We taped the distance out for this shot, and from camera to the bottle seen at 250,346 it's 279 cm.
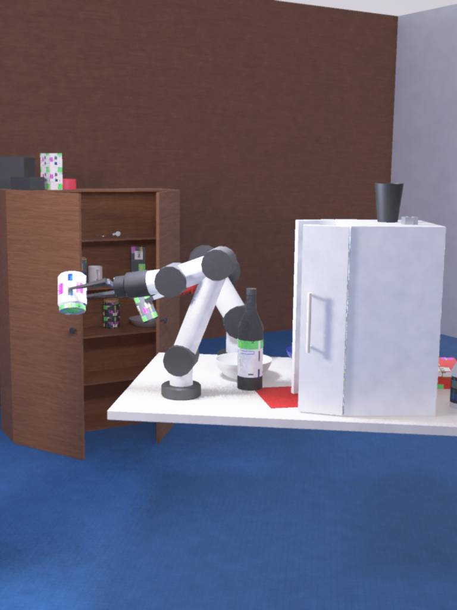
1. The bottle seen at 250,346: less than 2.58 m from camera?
No.
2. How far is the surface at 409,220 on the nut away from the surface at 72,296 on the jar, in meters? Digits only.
1.08
